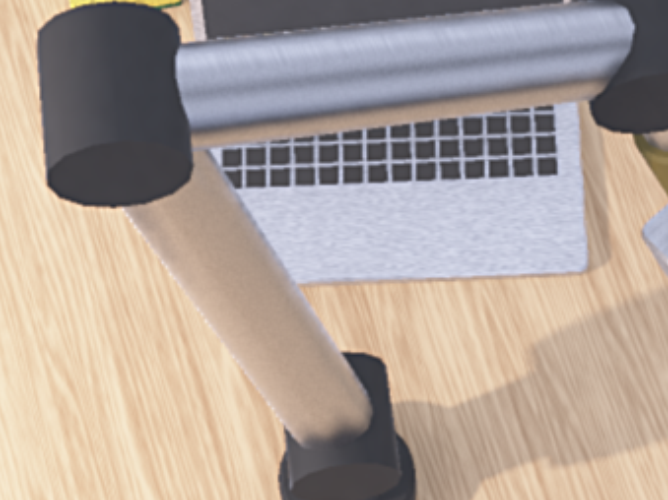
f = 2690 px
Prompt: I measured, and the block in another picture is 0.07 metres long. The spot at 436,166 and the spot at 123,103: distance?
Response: approx. 0.75 metres

